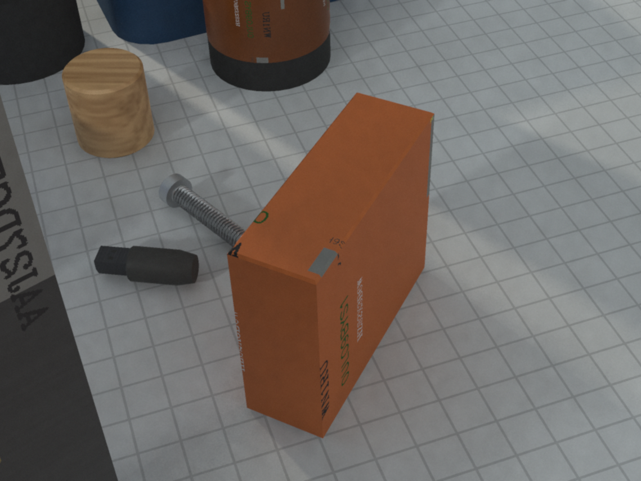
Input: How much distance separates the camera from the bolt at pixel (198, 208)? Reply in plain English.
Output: It's 370 millimetres away.
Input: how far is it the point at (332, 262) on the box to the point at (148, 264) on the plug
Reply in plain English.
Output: Approximately 105 millimetres.
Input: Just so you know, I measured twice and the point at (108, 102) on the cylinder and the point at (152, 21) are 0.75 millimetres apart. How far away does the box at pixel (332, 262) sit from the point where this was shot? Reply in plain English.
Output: 263 millimetres from the camera.
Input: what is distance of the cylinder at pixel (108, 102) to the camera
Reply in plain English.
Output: 387 millimetres, roughly.
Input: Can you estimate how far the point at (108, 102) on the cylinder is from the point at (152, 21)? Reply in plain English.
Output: About 87 millimetres, going by the photo. Is 0.75 millimetres a typo?
